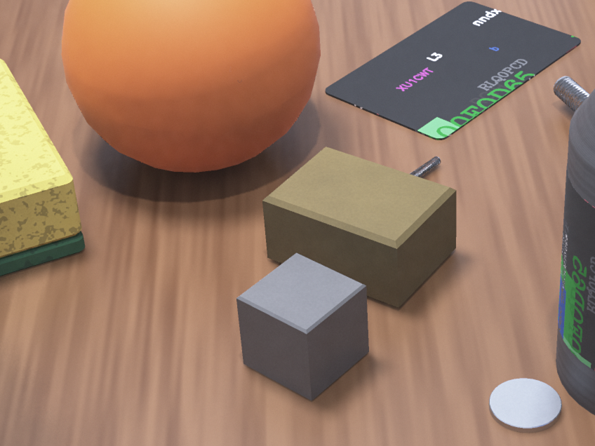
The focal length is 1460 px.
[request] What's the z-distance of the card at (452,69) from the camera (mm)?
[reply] 527 mm
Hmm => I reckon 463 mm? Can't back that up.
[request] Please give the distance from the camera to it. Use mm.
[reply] 527 mm
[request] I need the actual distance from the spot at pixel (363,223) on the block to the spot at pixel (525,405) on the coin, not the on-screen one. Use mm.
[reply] 71 mm
